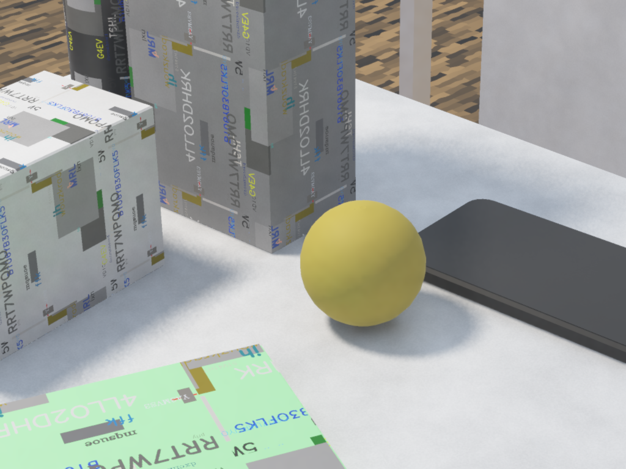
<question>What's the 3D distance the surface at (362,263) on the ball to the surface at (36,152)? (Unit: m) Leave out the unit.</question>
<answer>0.143</answer>
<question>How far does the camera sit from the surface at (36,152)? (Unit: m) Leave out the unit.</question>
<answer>0.602</answer>
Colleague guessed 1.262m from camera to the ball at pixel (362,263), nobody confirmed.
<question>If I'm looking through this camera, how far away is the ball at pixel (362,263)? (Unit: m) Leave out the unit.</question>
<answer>0.6</answer>
